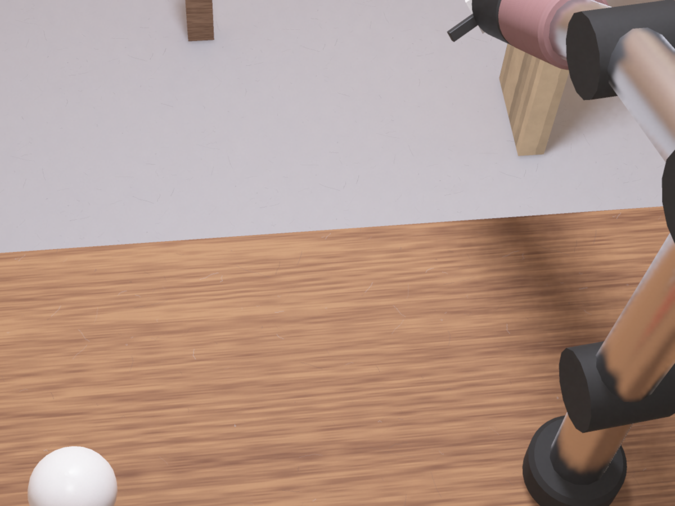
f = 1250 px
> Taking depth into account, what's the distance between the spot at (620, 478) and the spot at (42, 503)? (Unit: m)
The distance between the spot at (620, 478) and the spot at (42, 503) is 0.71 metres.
Straight line: 0.71 metres.
